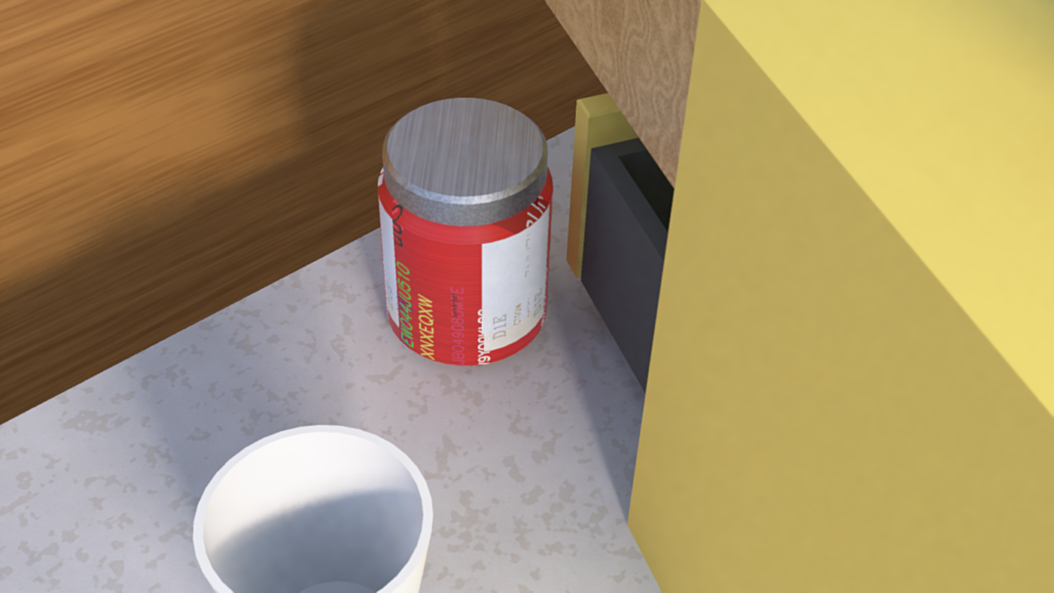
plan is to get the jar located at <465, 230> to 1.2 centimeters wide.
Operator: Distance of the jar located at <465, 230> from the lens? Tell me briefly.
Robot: It's 50 centimeters away.
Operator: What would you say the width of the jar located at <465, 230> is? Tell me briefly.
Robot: Around 6.7 centimeters across.
